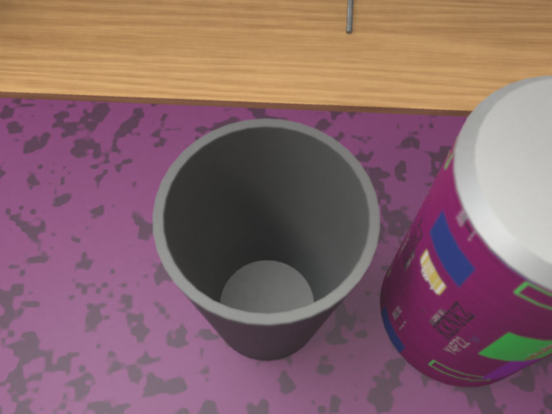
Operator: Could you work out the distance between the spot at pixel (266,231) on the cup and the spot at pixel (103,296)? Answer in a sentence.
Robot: Measured point to point, the spot at pixel (266,231) on the cup and the spot at pixel (103,296) are 79 mm apart.
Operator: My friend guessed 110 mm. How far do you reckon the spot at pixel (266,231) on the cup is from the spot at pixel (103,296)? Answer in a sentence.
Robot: A straight line from the spot at pixel (266,231) on the cup to the spot at pixel (103,296) would be 79 mm long.
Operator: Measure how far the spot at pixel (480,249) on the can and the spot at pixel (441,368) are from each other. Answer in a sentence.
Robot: The spot at pixel (480,249) on the can and the spot at pixel (441,368) are 92 mm apart.
